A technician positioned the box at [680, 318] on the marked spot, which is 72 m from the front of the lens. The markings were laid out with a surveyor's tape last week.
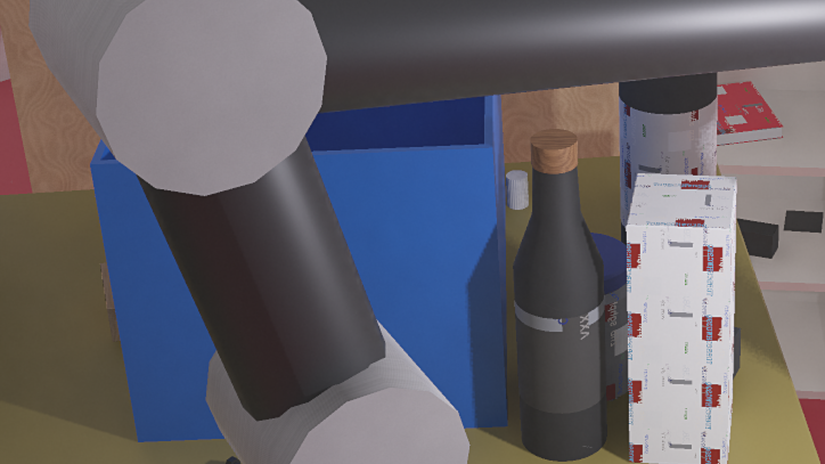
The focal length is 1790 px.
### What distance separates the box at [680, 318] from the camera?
Roughly 1.158 m. The 72 m figure must have the wrong number or unit.

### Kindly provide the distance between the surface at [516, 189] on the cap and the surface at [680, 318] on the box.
0.397 m.

